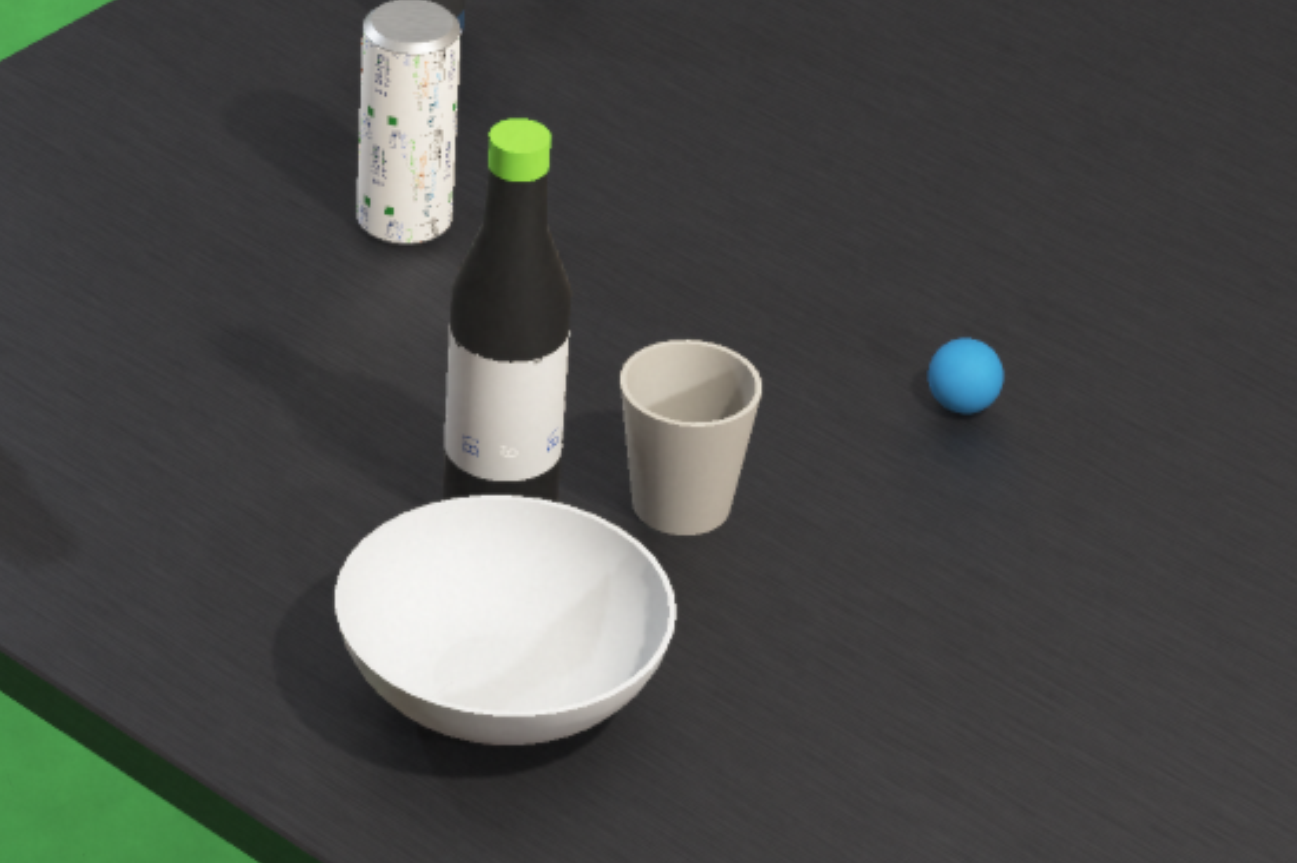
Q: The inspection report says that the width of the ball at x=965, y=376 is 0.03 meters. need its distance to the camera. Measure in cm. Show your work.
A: Real size ≈ 3.0 cm (as stated)
Edge pixels: (930, 376), (1003, 376)
Apparent size = 1003 - 930 = 73 px
Focal length ≈ 4820 px
Distance = focal length × real size / apparent size = 4820 × 3.0 / 73 = 198.1 cm
